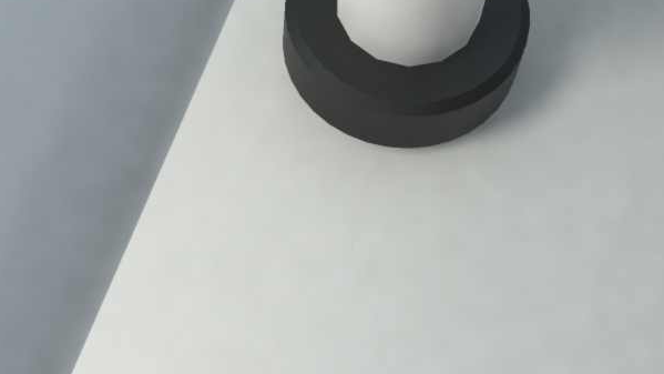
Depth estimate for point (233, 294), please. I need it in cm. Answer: About 61.7 cm
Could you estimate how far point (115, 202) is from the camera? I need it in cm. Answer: About 19.6 cm
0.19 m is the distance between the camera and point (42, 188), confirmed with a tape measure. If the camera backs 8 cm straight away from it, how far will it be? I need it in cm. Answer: 27 cm
